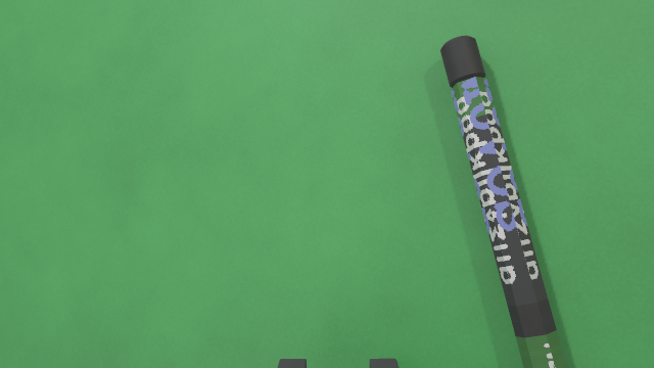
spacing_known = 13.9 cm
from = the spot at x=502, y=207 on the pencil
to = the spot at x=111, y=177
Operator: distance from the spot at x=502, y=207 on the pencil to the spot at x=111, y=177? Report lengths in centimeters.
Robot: 13.9 cm, going by the figure you gave.
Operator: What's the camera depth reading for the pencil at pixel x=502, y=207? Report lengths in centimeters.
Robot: That's 13.2 cm.
